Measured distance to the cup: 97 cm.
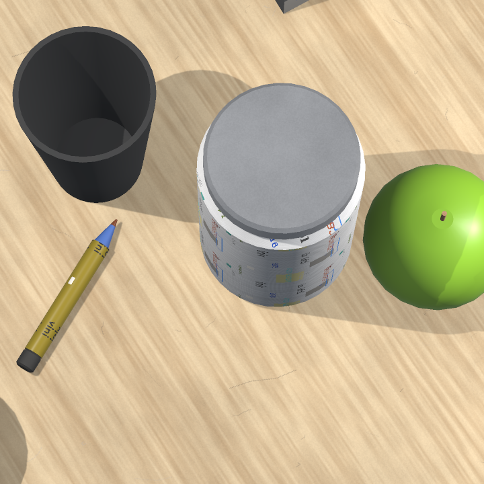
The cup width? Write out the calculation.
Depth ~ 97.0 cm, as given
Endpoints: (35, 148), (152, 70)
Size in pixels = sqrt((152 - 35)**2 + (148 - 70)**2) = 141 px
Focal length ~ 2190 px
Real size = depth * size in pixels / focal length = 97.0 * 141 / 2190 = 6.2 cm
